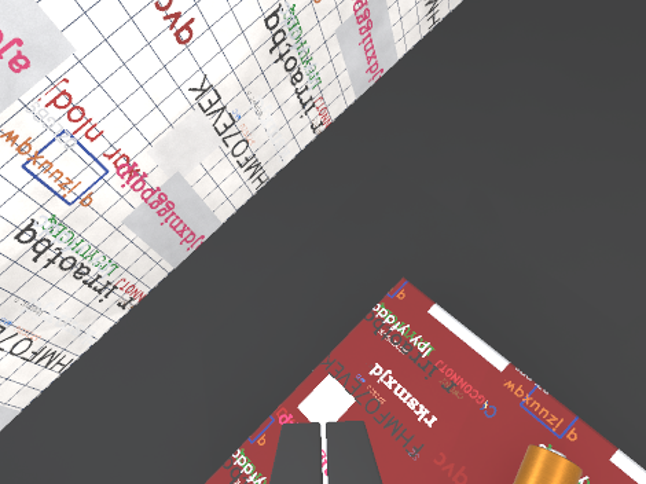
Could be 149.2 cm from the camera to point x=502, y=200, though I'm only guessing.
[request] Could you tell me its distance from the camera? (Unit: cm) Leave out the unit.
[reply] 22.8
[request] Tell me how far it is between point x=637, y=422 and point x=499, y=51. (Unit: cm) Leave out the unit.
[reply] 16.6
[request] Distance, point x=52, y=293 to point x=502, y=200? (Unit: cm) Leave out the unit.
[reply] 31.1
